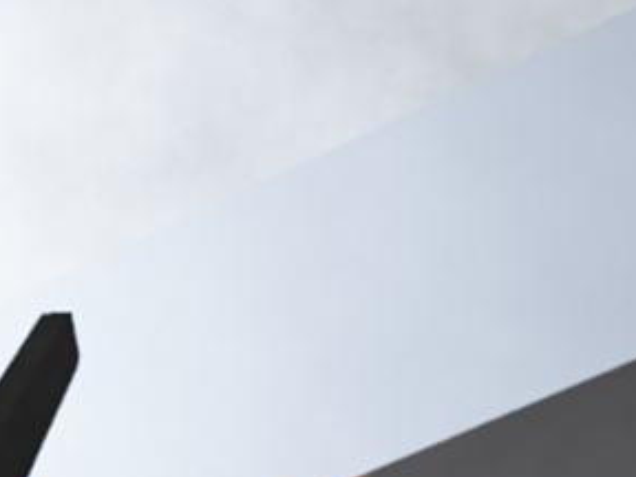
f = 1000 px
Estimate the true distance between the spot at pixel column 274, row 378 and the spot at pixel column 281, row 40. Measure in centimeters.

14.2

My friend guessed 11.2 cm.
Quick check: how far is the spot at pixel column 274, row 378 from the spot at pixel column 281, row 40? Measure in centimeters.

14.2

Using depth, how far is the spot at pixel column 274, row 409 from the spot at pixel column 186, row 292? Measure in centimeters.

6.3

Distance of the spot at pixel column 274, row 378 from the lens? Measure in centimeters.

41.3

